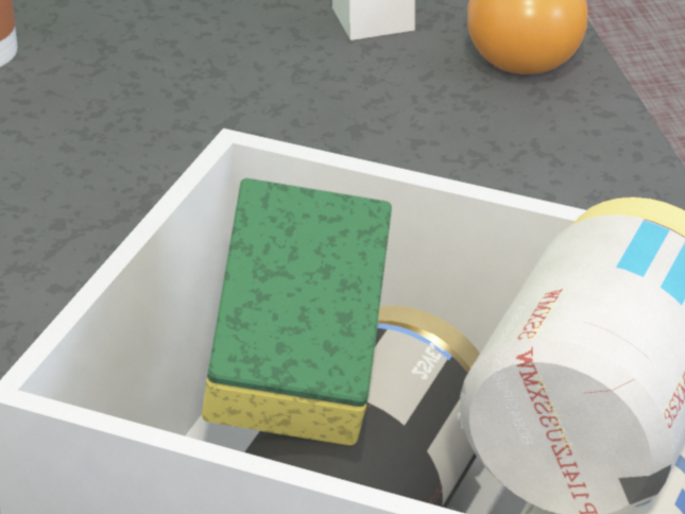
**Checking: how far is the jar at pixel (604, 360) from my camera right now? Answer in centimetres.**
84.2

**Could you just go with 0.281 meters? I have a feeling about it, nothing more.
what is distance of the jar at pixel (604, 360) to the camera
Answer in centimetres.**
84.2

